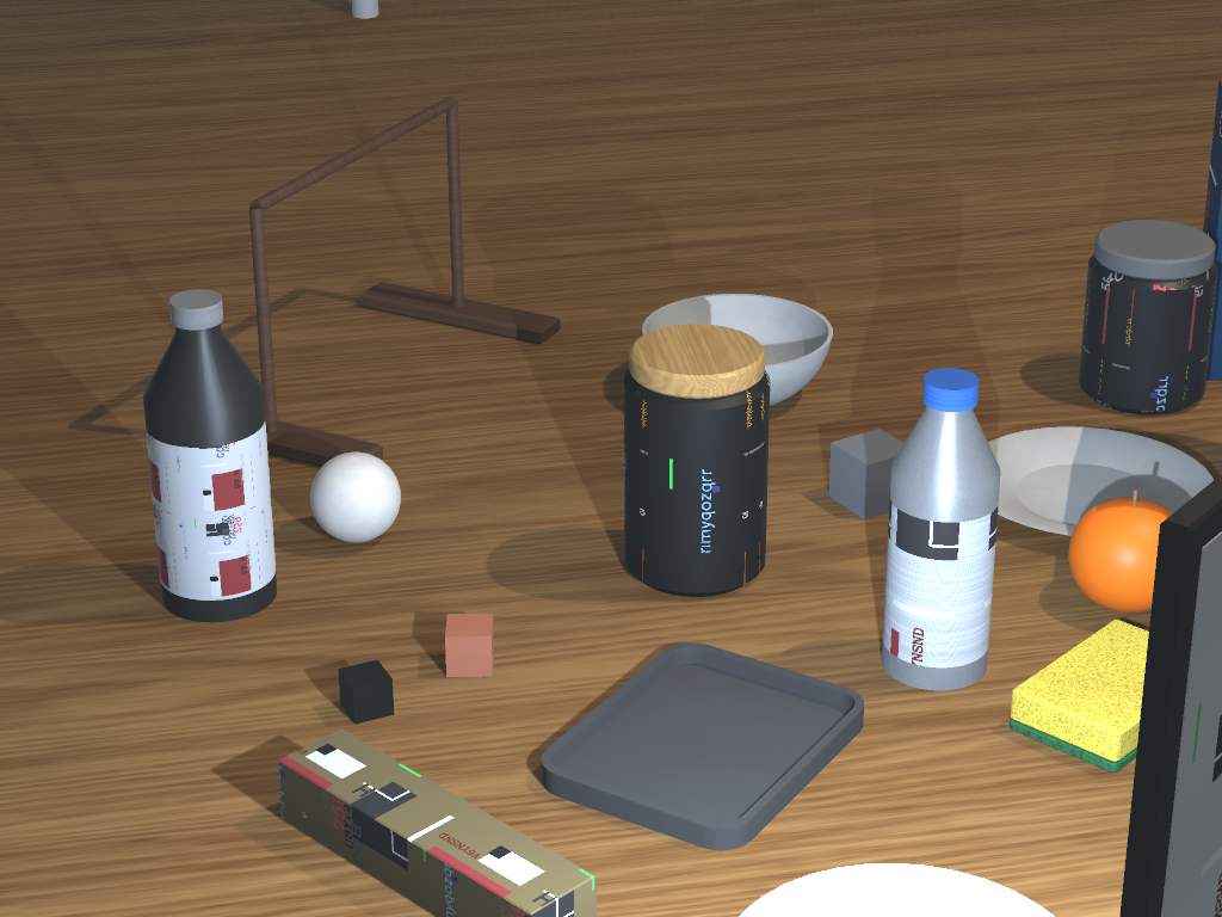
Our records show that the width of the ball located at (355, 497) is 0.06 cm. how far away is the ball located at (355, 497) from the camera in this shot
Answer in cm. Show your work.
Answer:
0.06 cm can't be right, so I'll go by the picture.
Physical size ≈ 5.6 cm
Opposite edges: (310, 497), (400, 497)
Size in the image = 400 - 310 = 90 px
Focal length ≈ 2530 px
Depth = focal length * physical size / size in the image = 2530 * 5.6 / 90 = 157.4 cm
